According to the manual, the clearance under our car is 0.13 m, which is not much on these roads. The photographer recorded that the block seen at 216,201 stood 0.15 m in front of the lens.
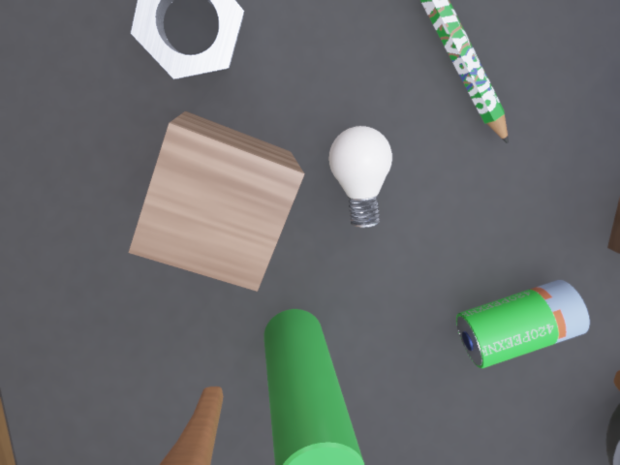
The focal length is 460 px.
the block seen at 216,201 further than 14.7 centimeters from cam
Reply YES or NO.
YES.
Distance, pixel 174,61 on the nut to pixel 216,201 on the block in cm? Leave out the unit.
5.2
